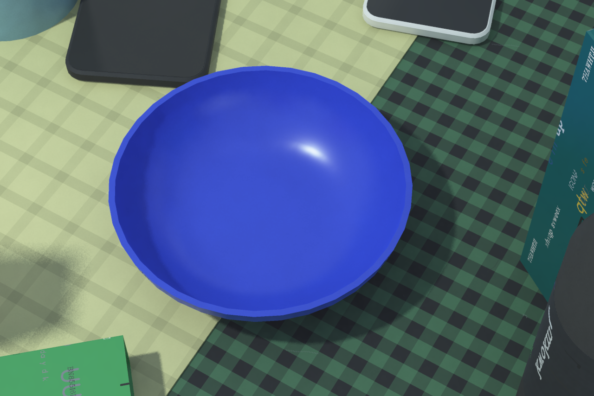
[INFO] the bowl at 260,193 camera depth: 61 centimetres
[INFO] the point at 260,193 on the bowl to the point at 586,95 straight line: 19.4 centimetres
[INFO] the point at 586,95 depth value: 47.1 centimetres
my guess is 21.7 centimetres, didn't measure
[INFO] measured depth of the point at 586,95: 47.1 centimetres
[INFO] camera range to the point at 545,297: 58 centimetres
